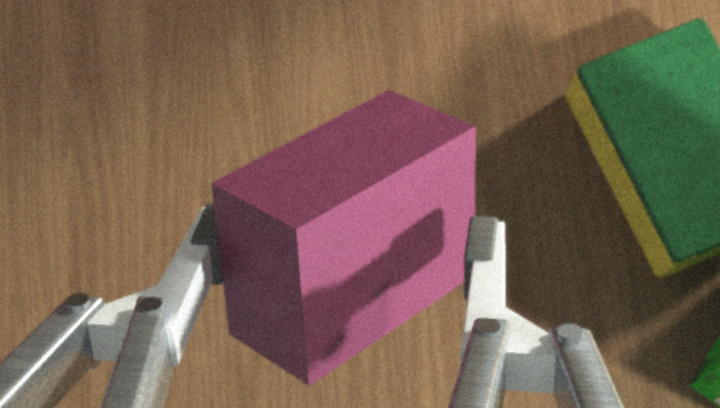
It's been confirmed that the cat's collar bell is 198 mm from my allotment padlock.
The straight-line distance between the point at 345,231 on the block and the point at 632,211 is 379 mm.
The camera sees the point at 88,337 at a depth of 262 mm.
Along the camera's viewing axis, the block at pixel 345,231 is 269 mm out.
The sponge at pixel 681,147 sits 612 mm from the camera.
